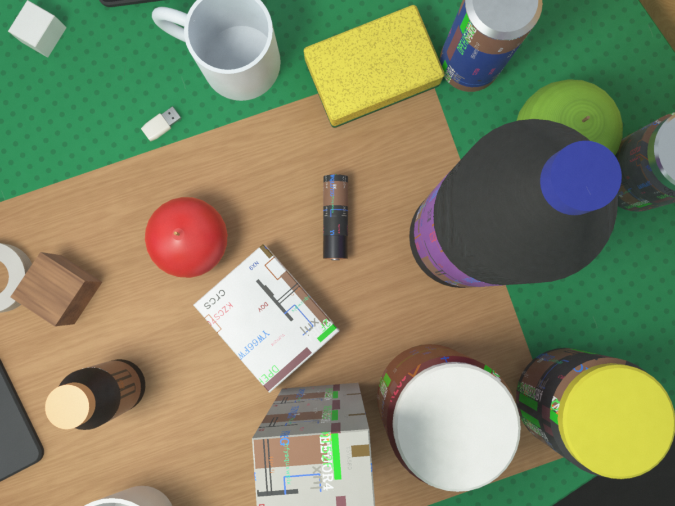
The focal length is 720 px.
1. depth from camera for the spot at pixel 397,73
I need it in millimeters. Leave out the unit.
591
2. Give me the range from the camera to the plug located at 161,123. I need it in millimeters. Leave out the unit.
613
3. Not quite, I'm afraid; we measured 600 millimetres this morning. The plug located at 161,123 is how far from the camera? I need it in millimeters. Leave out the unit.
600
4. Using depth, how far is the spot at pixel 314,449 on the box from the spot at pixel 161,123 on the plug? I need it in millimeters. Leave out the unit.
332
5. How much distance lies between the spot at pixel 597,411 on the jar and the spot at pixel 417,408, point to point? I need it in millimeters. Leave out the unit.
123
